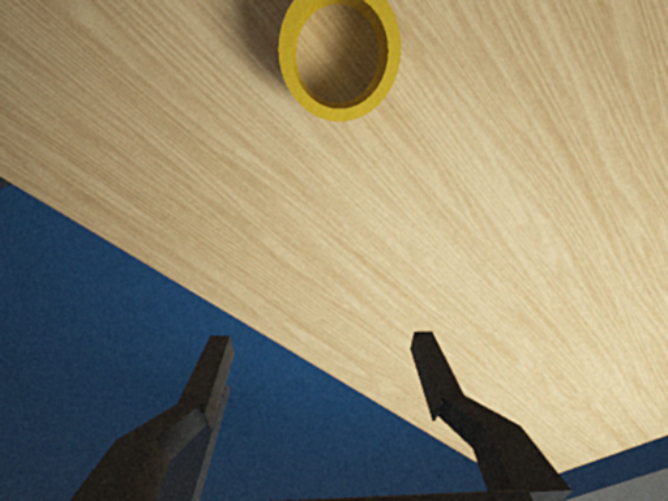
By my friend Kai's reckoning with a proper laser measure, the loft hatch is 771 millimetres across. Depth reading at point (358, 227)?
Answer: about 371 millimetres
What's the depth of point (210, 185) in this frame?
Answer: about 336 millimetres
